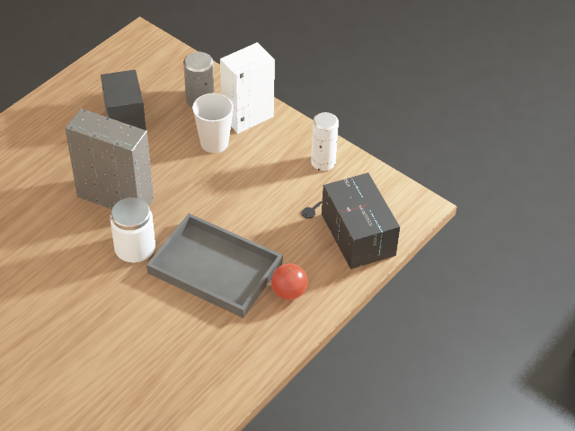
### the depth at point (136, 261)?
2.39 m

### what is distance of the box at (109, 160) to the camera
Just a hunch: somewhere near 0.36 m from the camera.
2.37 m

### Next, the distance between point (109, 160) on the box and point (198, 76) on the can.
0.35 m

